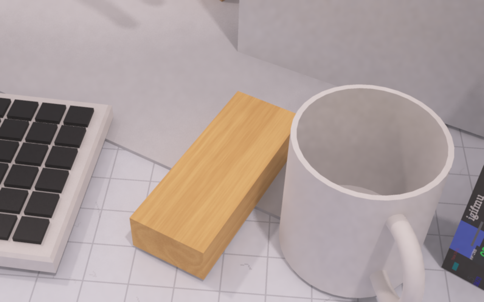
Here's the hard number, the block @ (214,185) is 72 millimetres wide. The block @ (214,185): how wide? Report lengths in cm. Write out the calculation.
True size ≈ 7.2 cm (given)
Answer: 7.2 cm
